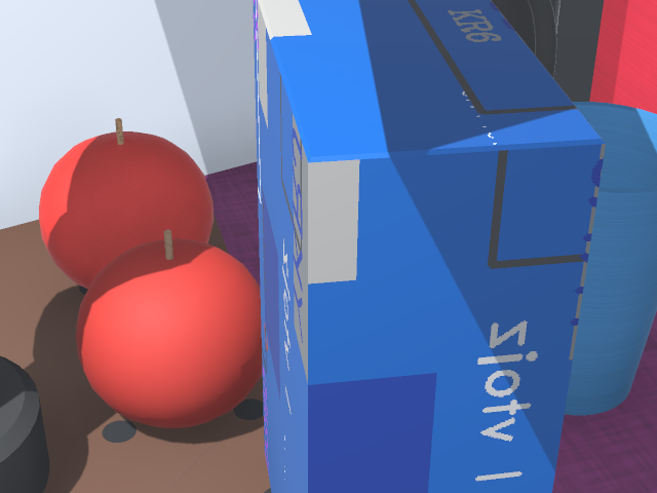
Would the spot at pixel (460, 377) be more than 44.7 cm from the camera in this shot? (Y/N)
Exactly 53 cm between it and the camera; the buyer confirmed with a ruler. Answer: Y
